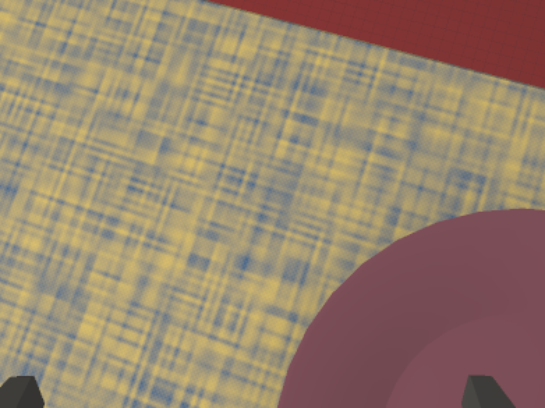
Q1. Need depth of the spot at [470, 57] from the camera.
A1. 103.6 cm

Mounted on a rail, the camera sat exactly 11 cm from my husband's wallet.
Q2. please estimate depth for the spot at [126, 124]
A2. 34.5 cm

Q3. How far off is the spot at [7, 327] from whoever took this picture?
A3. 33.7 cm

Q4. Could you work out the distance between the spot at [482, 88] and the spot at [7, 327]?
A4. 30.2 cm

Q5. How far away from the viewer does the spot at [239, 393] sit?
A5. 31.2 cm

